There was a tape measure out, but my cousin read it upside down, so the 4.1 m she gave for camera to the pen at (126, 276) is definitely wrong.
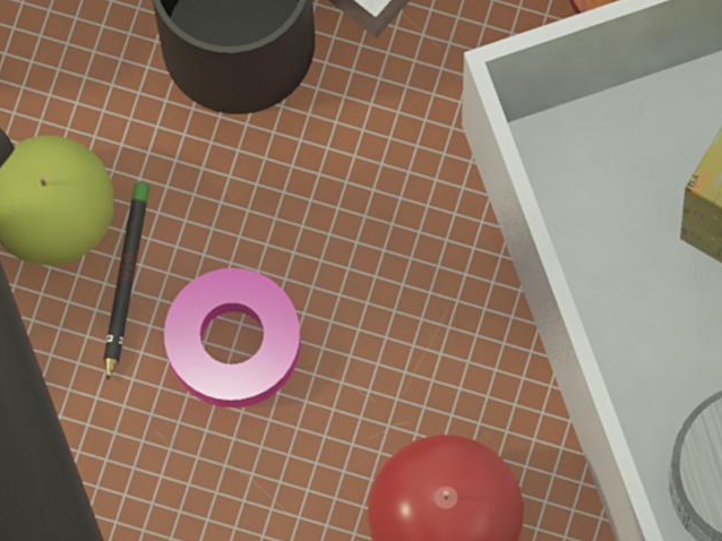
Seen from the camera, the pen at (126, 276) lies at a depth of 2.2 m.
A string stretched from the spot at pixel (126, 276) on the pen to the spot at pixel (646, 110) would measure 0.3 m.
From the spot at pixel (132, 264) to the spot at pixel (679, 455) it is 0.3 m.
